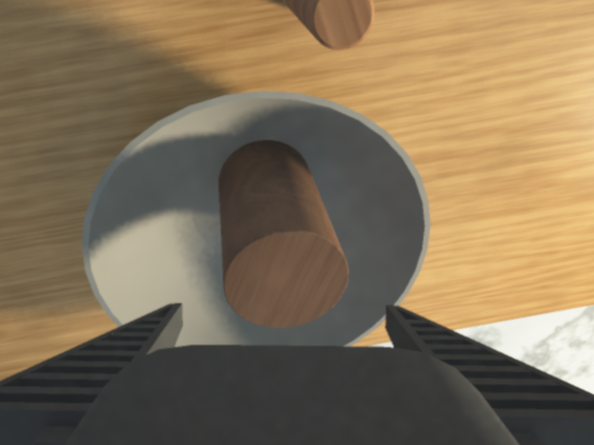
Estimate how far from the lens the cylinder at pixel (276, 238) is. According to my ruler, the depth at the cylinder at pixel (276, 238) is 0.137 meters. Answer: It's 0.137 meters.
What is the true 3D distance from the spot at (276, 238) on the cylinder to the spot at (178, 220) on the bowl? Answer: I get 0.082 meters.
